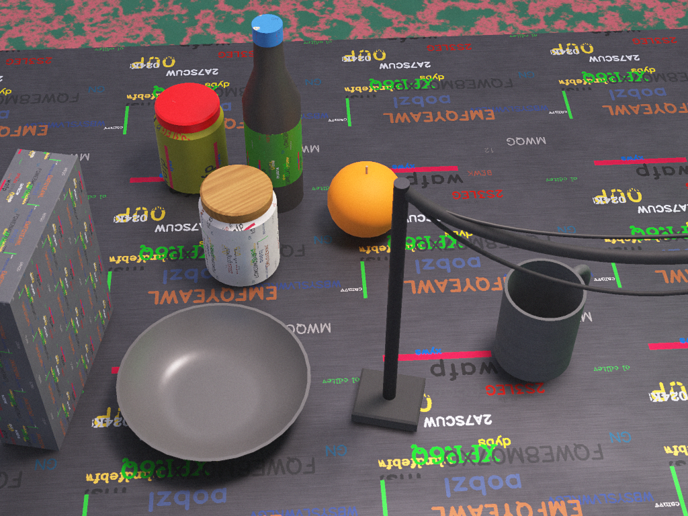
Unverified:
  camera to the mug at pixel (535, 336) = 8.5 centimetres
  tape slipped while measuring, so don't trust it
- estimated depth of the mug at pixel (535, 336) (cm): 104.3
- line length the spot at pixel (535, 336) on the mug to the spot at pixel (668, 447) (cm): 15.9
